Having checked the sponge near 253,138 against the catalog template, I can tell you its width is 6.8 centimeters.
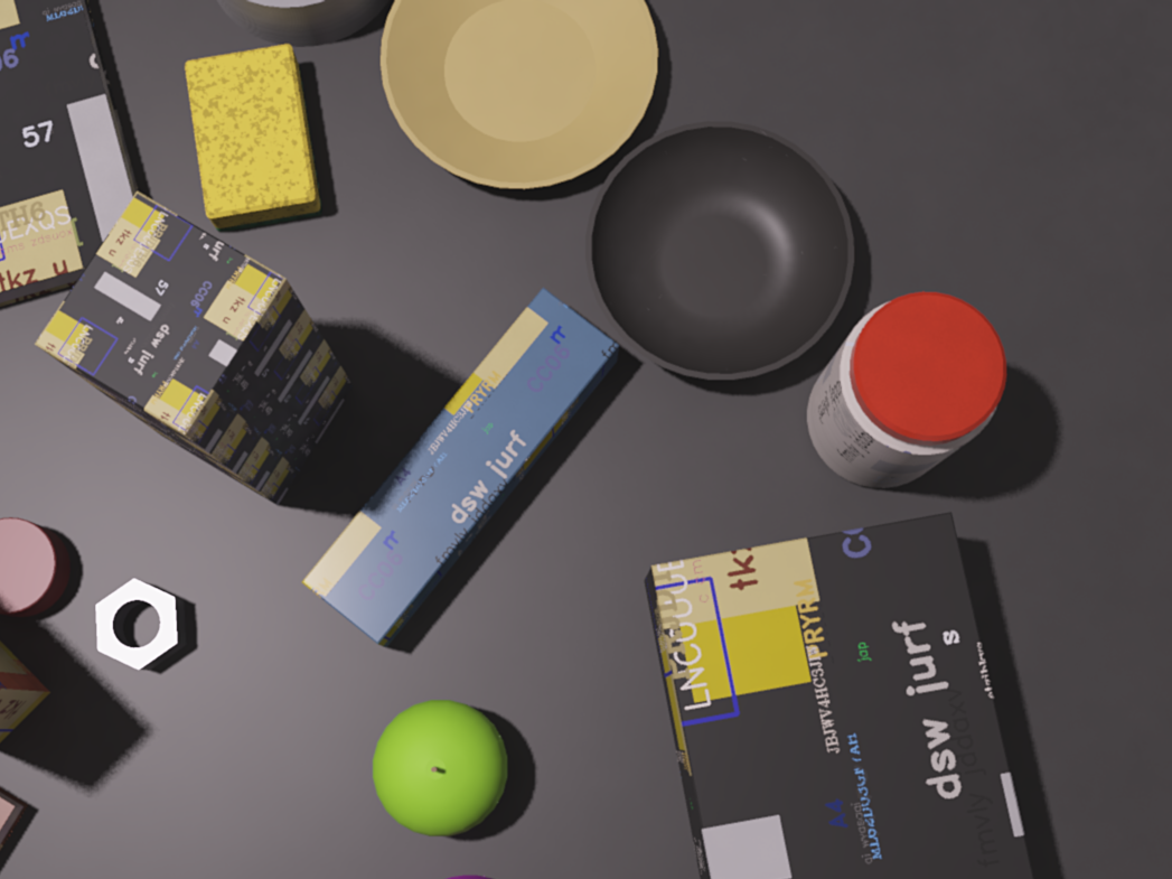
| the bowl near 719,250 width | 15.8 centimeters |
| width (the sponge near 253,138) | 6.8 centimeters |
